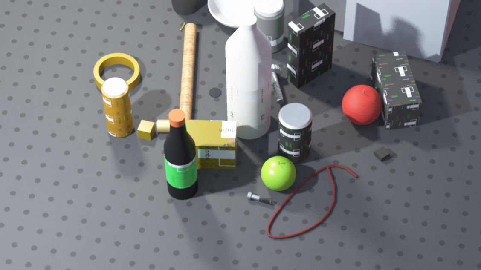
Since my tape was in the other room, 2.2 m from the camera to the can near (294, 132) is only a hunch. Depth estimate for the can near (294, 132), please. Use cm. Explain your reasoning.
Physical size ≈ 6.4 cm
Endpoints: (278, 132), (310, 133)
Size in the image = √((310 − 278)² + (133 − 132)²) = 32 px
Focal length ≈ 1260 px
Depth = focal length × physical size / size in the image = 1260 × 6.4 / 32 = 252.0 cm
